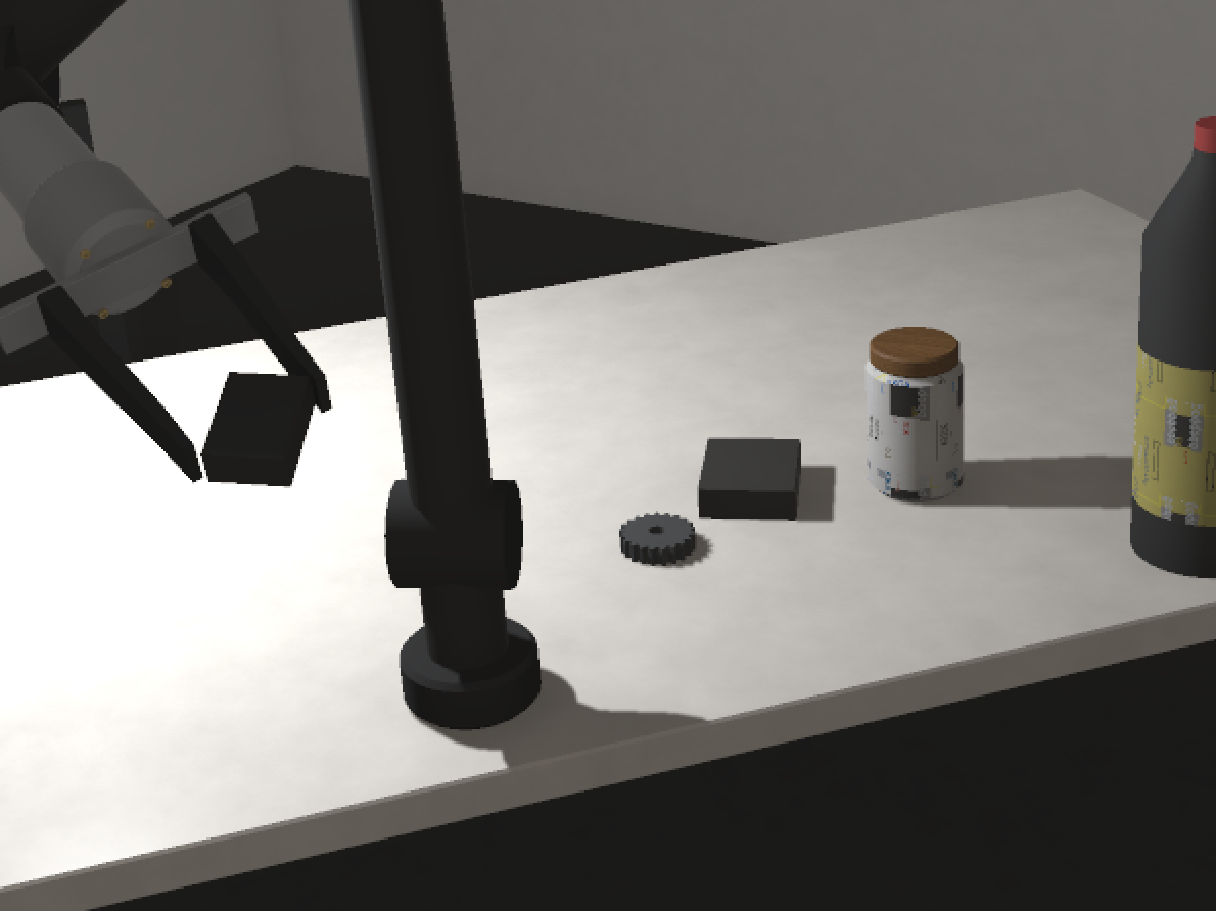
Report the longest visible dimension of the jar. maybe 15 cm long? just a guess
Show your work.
Distance from the camera ≈ 133.1 cm
Endpoints: (915, 327), (915, 501)
Span in the image = 501 − 327 = 174 px
Focal length ≈ 1760 px
Real span = distance from the camera × span in the image ÷ focal length = 133.1 × 174 ÷ 1760 = 13.2 cm
